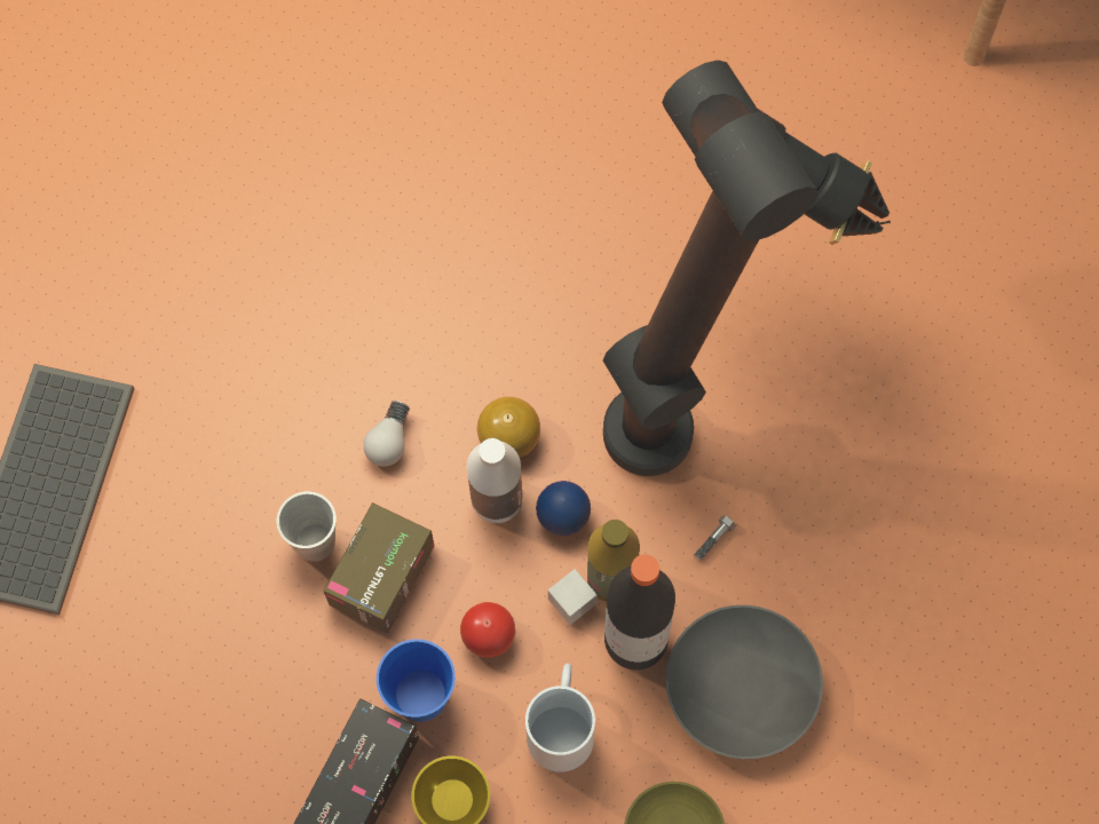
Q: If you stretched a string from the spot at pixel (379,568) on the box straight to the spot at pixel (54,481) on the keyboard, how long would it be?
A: 1.4 ft
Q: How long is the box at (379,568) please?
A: 0.4 ft
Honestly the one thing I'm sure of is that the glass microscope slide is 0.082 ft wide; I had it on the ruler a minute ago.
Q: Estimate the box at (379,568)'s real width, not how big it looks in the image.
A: 0.3 ft
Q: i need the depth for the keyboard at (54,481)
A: 8.2 ft
